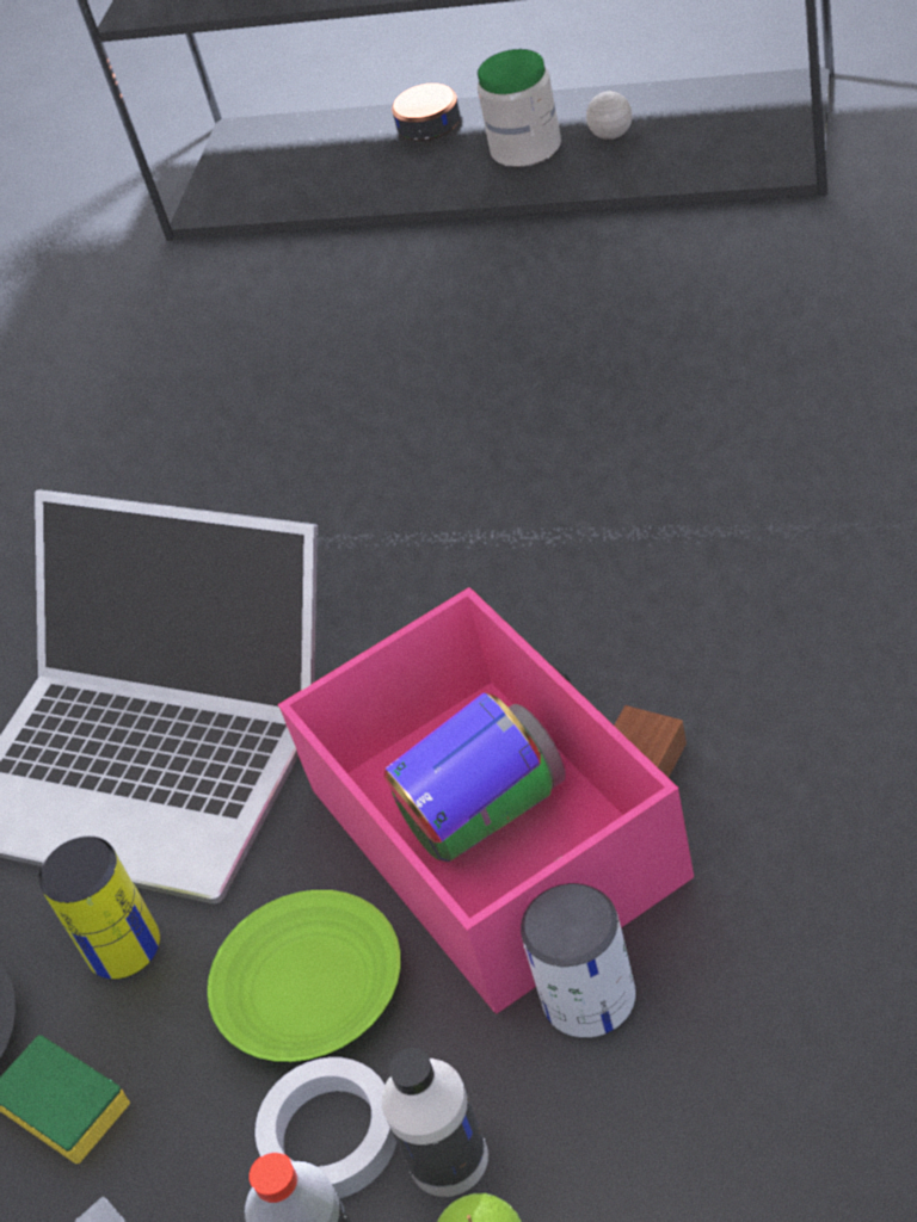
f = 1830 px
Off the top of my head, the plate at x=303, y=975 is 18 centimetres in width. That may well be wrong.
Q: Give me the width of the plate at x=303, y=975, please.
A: 16 centimetres
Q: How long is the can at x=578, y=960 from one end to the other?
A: 13 centimetres
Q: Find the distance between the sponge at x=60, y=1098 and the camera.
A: 145 centimetres
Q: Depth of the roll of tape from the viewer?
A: 143 centimetres
